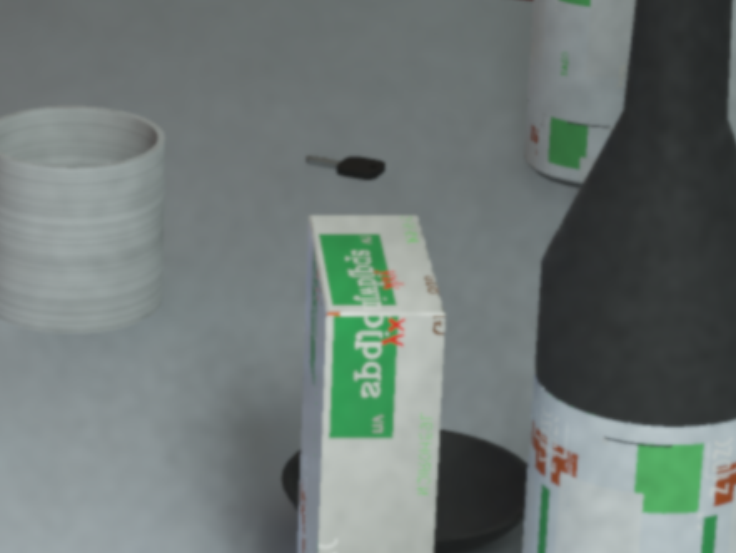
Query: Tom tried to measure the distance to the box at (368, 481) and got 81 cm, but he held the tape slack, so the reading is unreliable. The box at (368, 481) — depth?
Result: approx. 99.4 cm
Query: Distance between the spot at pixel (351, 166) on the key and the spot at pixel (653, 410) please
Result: approx. 63.9 cm
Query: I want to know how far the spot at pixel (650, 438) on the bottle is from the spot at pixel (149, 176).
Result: approx. 46.2 cm
